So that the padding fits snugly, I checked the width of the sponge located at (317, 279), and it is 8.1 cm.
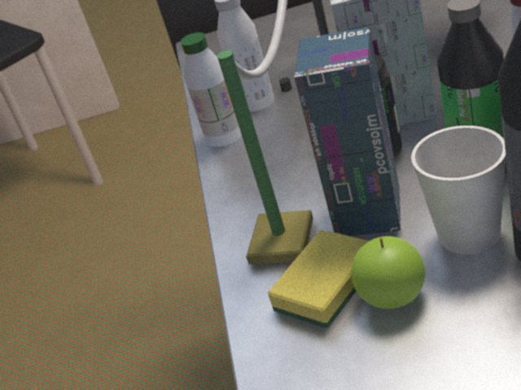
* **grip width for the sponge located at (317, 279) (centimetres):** 8.1
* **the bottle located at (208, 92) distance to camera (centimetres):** 122.5
